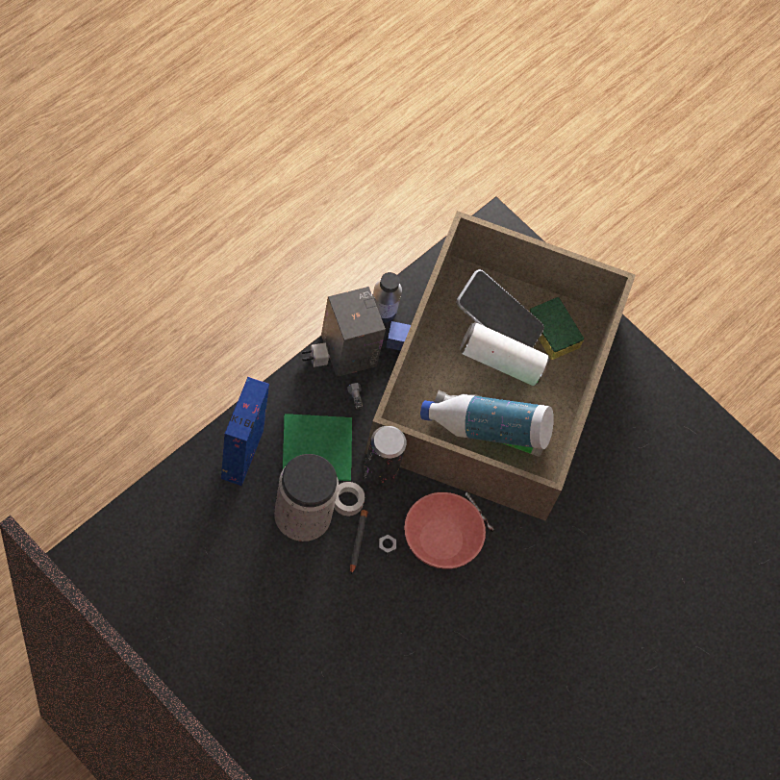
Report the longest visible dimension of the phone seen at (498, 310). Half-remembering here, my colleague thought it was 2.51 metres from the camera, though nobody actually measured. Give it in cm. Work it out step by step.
Depth ≈ 287.6 cm
Opposite edges: (467, 285), (534, 344)
Span in the image = √((534 - 467)² + (344 - 285)²) = 89 px
Focal length ≈ 1820 px
Real span = depth · span in the image / focal length = 287.6 · 89 / 1820 = 14.1 cm
